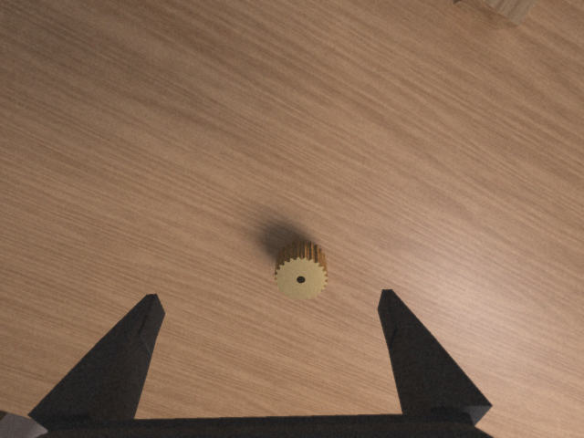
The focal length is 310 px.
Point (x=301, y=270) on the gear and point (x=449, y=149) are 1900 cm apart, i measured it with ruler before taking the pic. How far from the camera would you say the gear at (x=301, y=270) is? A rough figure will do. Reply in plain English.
Around 19 cm.

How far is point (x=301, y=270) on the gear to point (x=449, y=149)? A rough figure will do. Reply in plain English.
It looks closer to 11 cm, so I'd double-check that 1900 cm.

